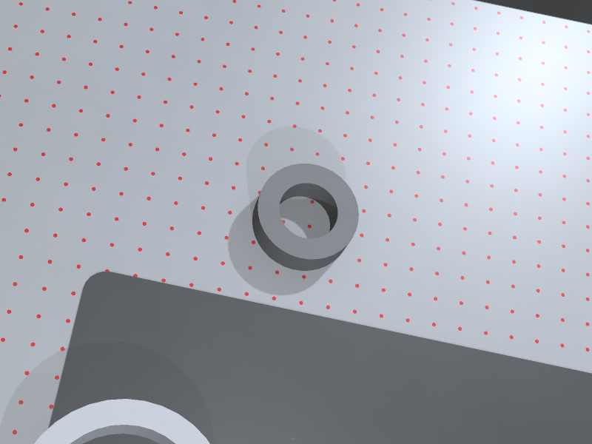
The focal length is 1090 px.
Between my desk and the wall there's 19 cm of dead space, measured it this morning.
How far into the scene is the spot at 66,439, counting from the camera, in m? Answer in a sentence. I'd estimate 0.507 meters.
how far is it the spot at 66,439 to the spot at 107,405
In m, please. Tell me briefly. Roughly 0.024 meters in a straight line.
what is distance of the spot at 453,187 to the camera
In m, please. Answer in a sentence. It's roughly 0.623 meters from the lens.
